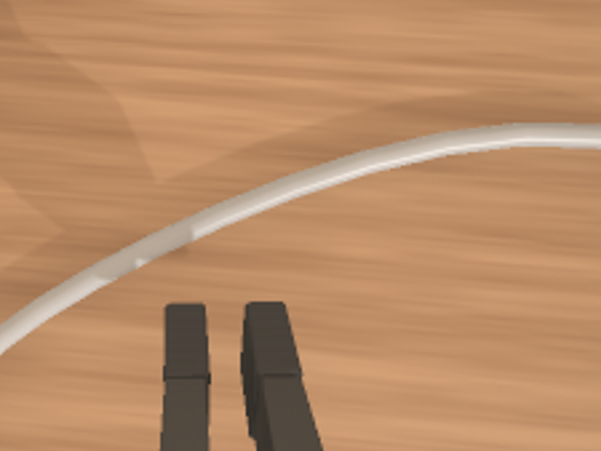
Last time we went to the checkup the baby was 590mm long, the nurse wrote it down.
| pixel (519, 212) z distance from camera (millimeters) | 161 |
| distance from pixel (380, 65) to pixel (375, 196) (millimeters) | 38 |
